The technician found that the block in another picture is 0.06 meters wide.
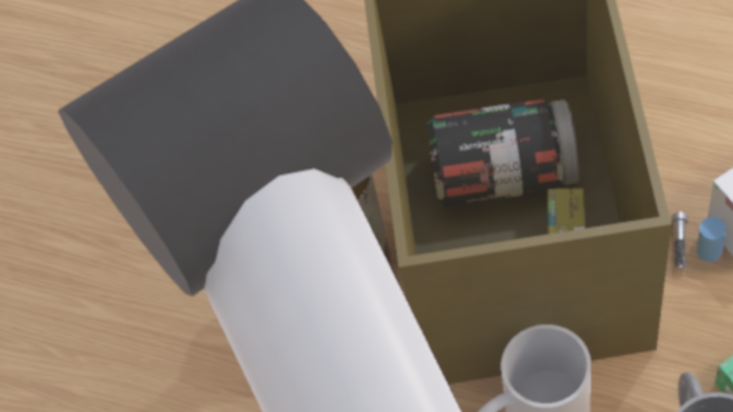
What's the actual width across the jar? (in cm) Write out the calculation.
Depth ≈ 125.4 cm
Edges: (497, 107), (511, 196)
Apparent size = √((511 - 497)² + (196 - 107)²) = 90 px
Focal length ≈ 1420 px
Actual size = depth · apparent size / focal length = 125.4 · 90 / 1420 = 7.9 cm
